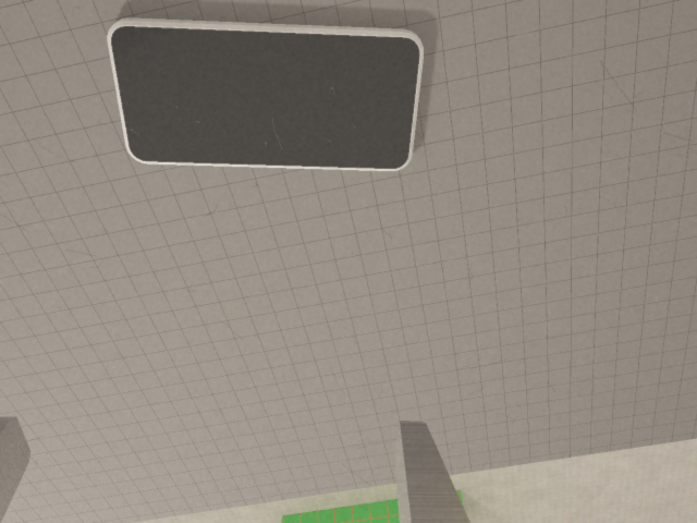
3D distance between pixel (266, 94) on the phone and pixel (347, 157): 51 mm
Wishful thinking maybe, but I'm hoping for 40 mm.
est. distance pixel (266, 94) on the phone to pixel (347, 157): 51 mm
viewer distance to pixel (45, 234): 335 mm
